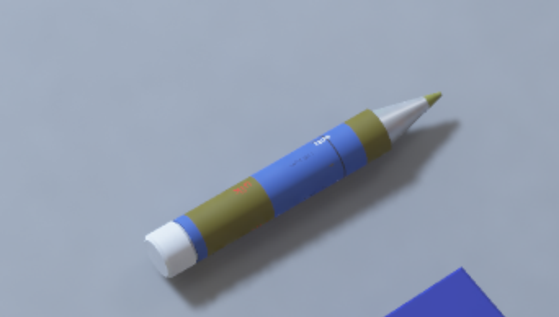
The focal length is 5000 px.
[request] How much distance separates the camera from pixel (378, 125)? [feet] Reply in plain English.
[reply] 5.1 feet from the camera.
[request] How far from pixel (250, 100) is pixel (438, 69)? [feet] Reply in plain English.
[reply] The distance is about 0.2 feet.
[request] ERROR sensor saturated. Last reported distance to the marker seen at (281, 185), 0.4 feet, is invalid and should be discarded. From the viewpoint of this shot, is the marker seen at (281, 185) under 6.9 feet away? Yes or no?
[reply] yes
